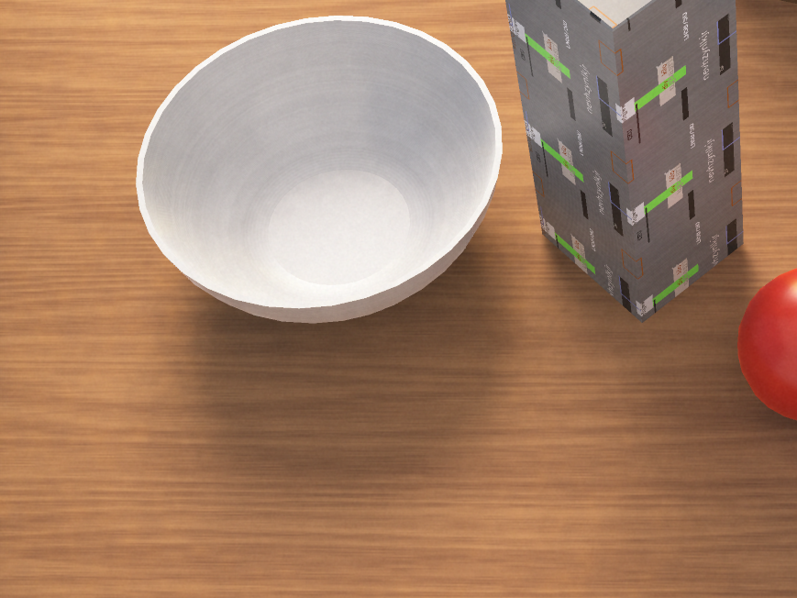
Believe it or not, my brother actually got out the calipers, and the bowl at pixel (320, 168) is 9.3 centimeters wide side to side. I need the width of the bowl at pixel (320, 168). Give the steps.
Real size = 9.3 cm, as given
No estimate is needed, so the answer is 9.3 cm.
